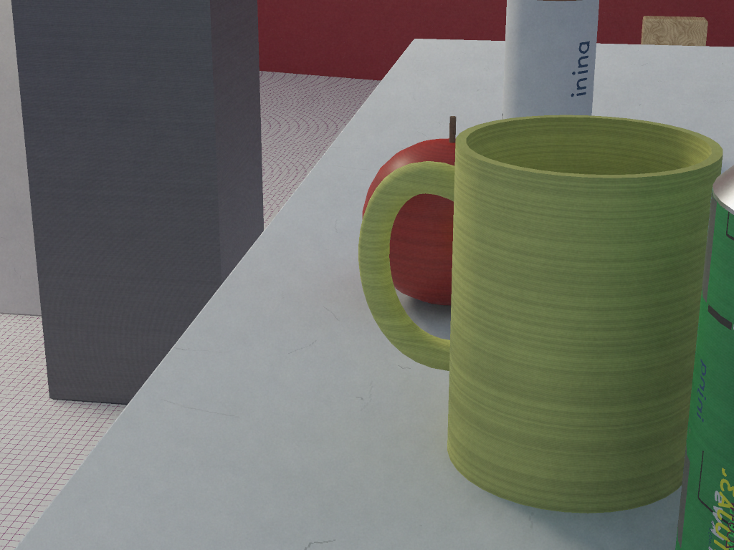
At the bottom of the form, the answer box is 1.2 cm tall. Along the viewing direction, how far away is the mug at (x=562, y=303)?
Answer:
approx. 31.9 cm
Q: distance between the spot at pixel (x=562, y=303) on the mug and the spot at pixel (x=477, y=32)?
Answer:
approx. 389.8 cm
